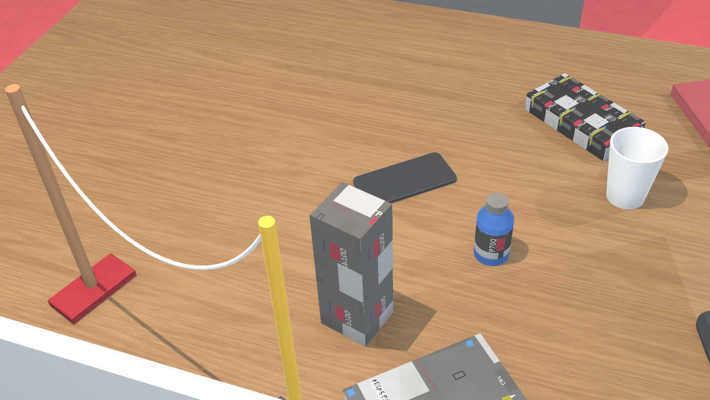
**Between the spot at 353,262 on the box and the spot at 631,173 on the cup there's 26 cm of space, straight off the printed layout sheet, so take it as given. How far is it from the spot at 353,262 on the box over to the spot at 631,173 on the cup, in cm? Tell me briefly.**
Straight line: 26 cm.

